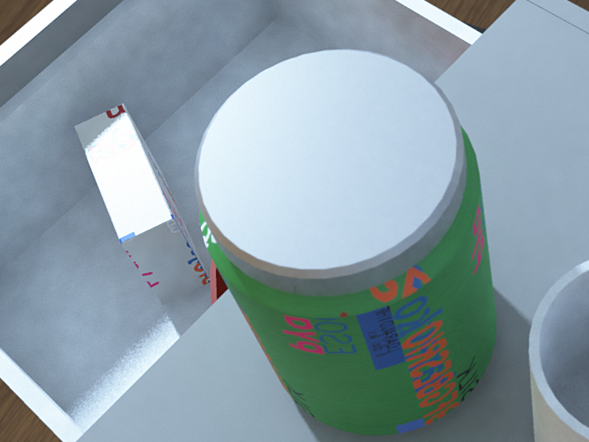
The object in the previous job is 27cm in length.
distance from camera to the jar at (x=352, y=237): 32cm
